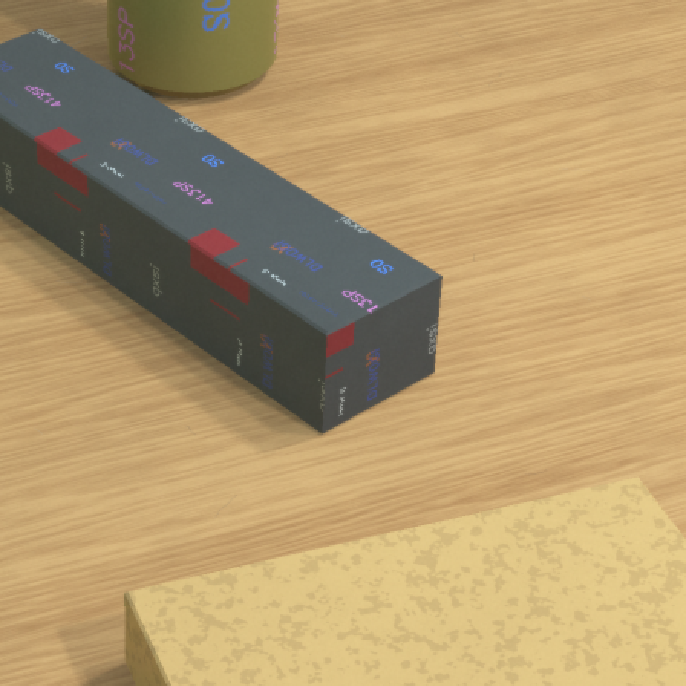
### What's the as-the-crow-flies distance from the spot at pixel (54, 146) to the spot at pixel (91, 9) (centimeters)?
16.5

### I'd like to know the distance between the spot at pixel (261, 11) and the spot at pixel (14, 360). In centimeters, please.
18.5

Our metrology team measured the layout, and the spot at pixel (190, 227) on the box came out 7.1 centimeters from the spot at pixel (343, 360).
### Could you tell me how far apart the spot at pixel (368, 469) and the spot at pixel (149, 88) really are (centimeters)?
23.1

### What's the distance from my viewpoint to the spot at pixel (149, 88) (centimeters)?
88

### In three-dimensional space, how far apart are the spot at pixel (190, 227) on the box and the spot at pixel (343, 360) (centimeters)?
7.1

